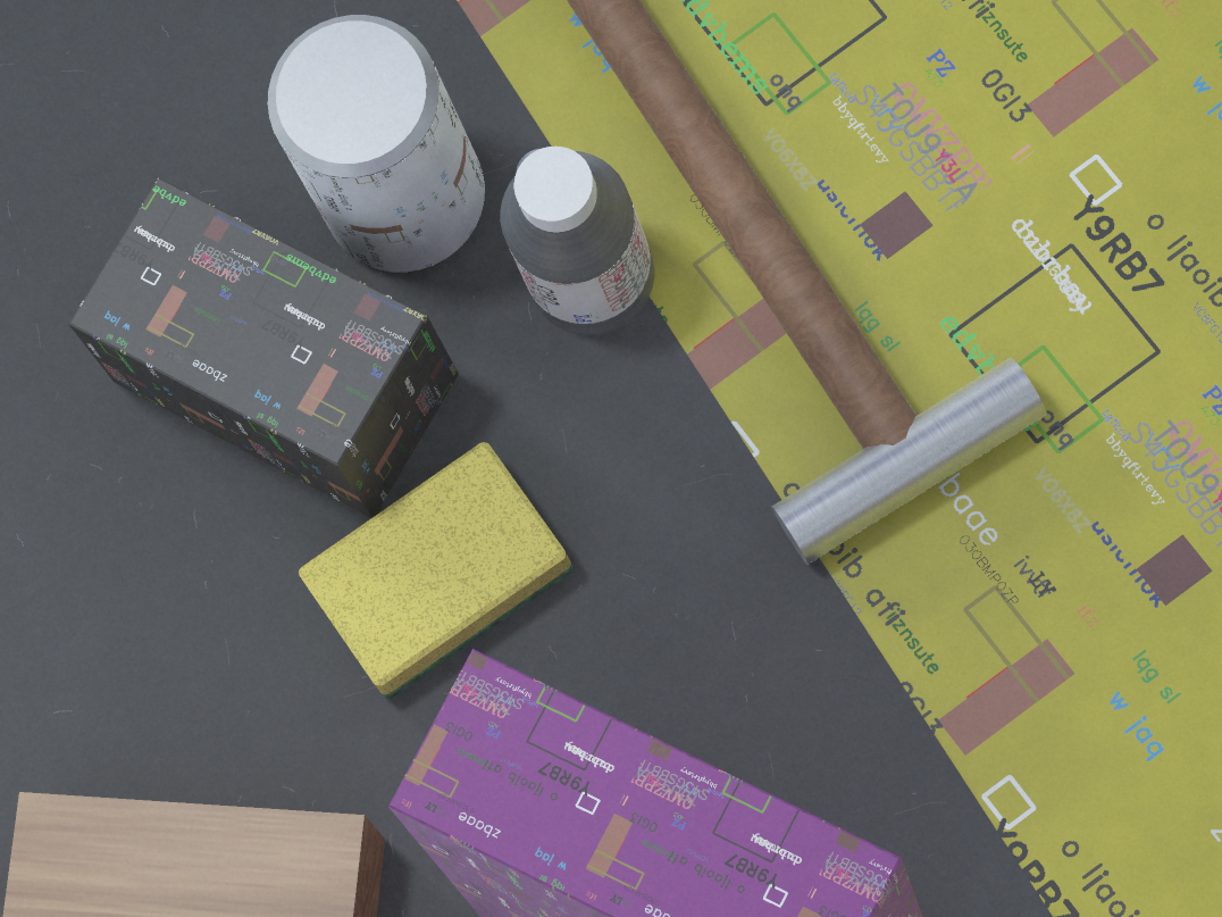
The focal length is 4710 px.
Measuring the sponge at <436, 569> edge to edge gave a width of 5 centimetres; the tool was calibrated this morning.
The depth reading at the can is 144 centimetres.
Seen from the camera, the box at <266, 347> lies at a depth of 146 centimetres.
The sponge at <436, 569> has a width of 5 centimetres.
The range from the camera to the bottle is 145 centimetres.
